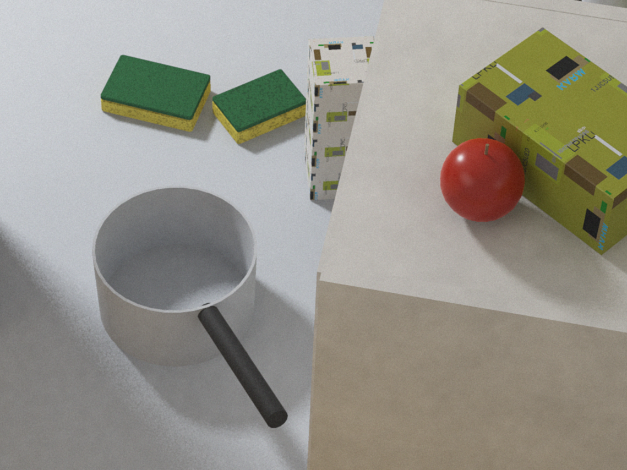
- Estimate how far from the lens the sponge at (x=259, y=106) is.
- 2.25 metres.
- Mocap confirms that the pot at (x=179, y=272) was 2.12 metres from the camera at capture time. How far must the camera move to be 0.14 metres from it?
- 1.98 metres.
